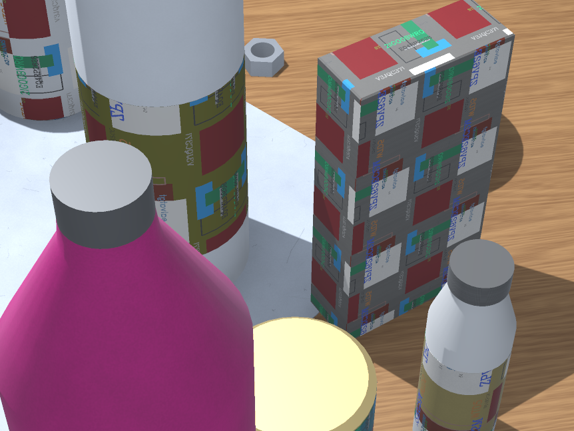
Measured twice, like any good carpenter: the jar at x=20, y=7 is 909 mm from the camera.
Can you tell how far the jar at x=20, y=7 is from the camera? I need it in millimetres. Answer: 909 mm
